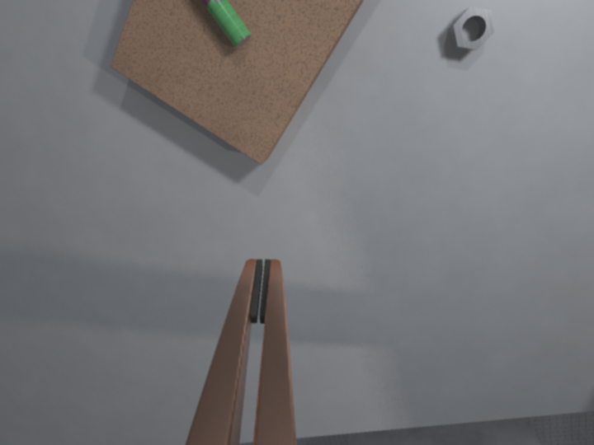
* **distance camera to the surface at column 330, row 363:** 51cm.
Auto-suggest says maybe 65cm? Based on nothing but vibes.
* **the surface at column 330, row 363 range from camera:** 51cm.
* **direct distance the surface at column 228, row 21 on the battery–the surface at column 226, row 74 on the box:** 5cm.
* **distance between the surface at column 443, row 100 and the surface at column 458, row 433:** 128cm.
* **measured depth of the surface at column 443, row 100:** 35cm.
